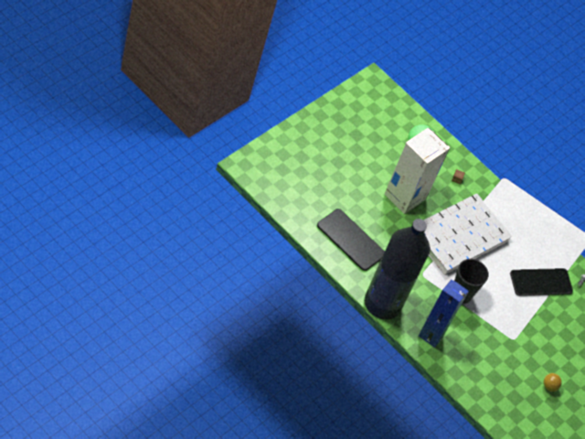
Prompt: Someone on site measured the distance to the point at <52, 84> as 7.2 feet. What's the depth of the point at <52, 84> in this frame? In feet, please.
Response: 7.2 feet

